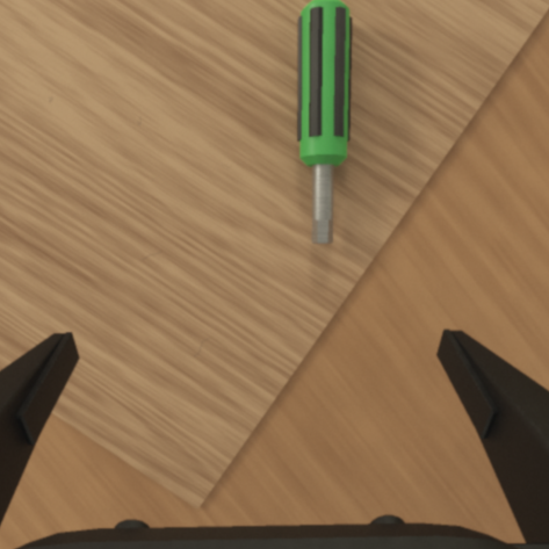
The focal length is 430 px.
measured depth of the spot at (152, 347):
8 inches
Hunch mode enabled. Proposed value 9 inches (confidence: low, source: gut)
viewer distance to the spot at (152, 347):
8 inches
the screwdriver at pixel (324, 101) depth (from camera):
7 inches
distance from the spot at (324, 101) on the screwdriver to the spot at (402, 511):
8 inches
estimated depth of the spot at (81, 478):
9 inches
